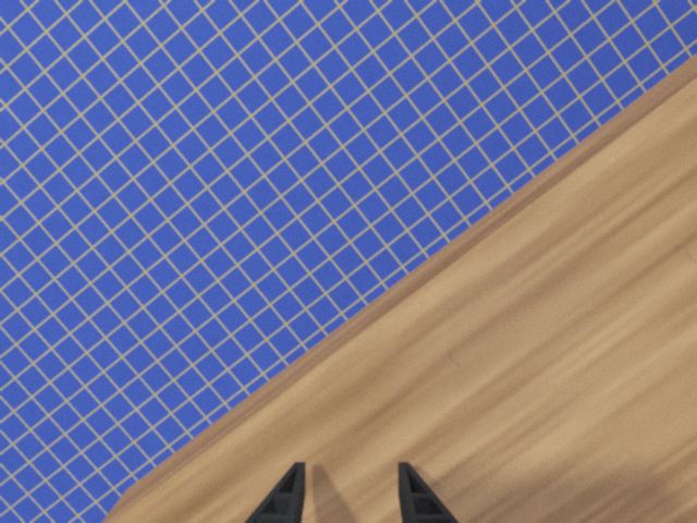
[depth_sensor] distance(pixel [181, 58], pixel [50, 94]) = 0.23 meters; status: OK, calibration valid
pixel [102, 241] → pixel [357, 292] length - 0.453 meters.
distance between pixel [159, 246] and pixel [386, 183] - 0.408 meters.
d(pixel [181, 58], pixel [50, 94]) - 0.23 meters.
